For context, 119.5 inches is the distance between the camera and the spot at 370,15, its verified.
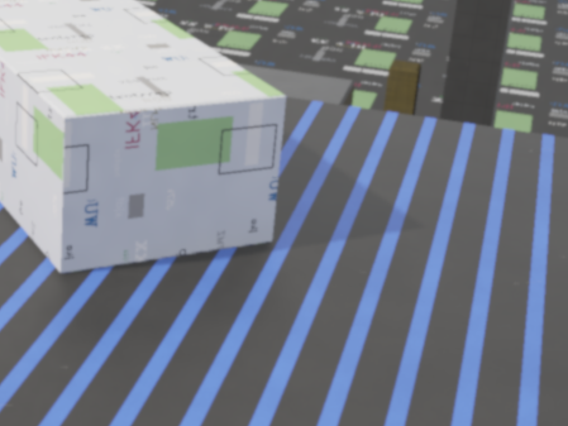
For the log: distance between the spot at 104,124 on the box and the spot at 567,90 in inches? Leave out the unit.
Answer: 92.8
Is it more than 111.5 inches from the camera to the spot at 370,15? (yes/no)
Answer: Yes
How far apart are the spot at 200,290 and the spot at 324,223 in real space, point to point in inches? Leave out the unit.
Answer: 2.6
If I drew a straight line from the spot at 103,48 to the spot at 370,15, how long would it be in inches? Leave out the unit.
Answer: 104.9
